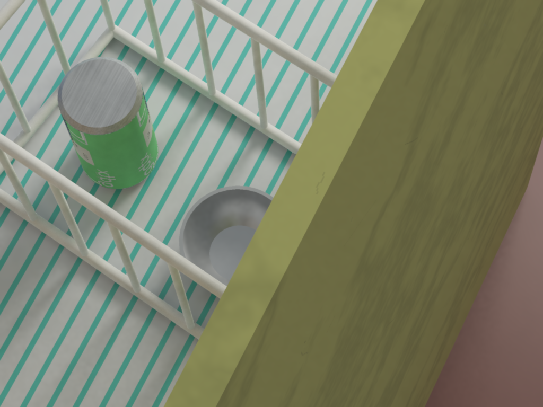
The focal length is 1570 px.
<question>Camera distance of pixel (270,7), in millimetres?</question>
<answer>Approx. 1365 mm.</answer>
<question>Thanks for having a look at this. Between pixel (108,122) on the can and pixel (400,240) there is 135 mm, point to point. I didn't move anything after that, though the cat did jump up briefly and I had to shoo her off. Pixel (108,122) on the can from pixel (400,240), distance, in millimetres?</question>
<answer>135 mm.</answer>
